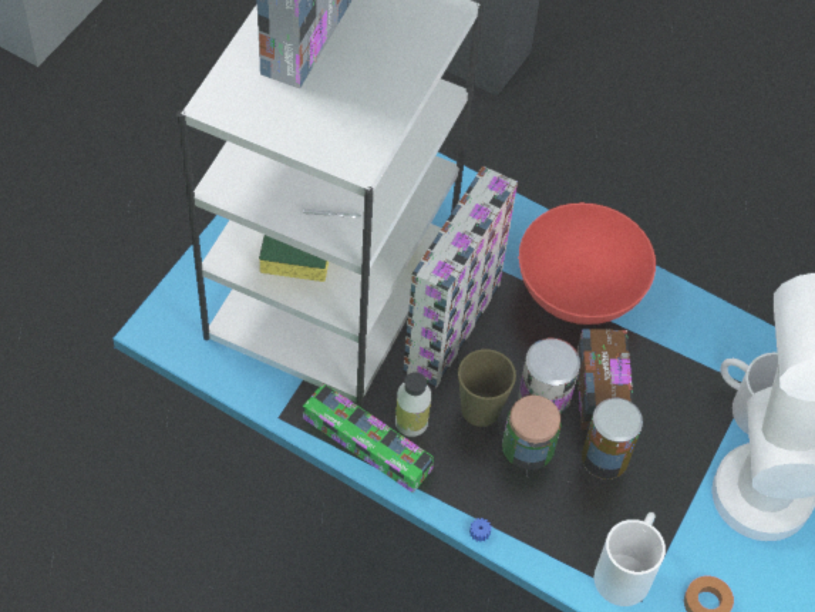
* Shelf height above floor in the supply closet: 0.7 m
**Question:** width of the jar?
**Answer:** 0.07 m

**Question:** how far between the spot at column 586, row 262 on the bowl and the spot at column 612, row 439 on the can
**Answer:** 0.37 m

